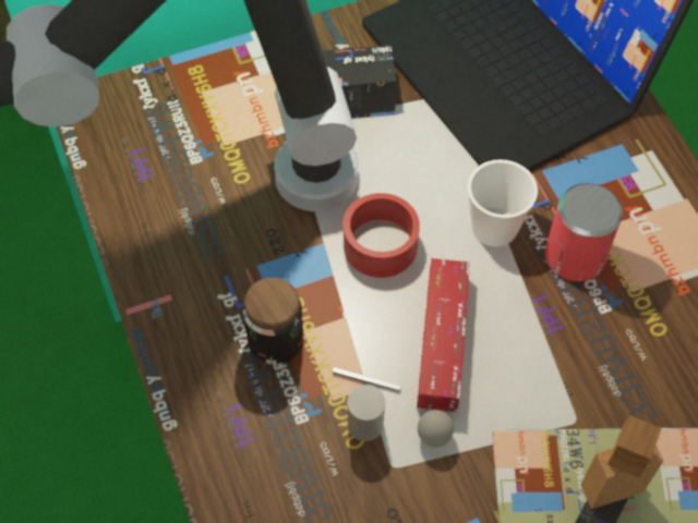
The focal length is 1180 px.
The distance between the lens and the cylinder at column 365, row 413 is 128.1 centimeters.
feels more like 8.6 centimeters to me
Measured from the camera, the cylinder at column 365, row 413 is 128.1 centimeters away.
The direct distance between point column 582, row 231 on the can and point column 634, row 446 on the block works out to 29.5 centimeters.
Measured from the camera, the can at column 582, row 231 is 134.6 centimeters away.
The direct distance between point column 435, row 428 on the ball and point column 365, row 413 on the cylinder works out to 8 centimeters.
